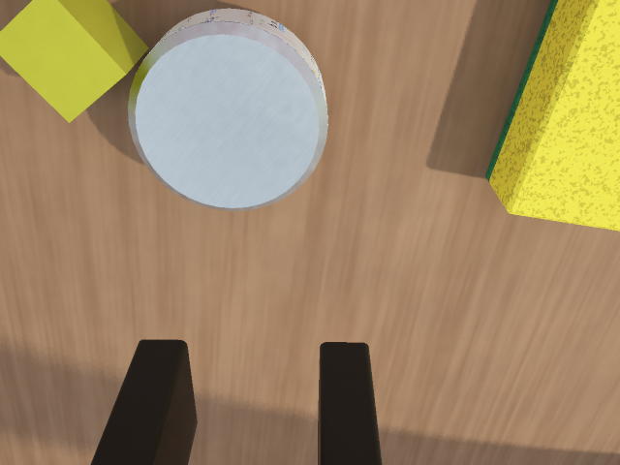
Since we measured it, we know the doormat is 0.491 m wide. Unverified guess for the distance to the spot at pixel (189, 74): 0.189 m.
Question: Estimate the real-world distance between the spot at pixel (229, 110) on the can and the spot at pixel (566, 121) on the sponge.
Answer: About 0.141 m.

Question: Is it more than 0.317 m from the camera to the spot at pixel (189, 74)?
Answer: Nope.

